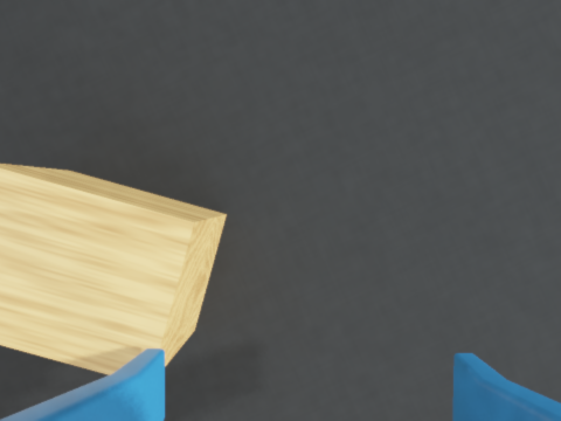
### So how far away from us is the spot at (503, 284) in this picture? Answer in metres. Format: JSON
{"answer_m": 0.219}

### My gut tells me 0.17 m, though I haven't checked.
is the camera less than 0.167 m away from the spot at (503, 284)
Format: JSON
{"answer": false}

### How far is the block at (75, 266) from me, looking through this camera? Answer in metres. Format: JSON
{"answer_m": 0.16}

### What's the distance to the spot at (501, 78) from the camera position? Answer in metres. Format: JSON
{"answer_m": 0.216}

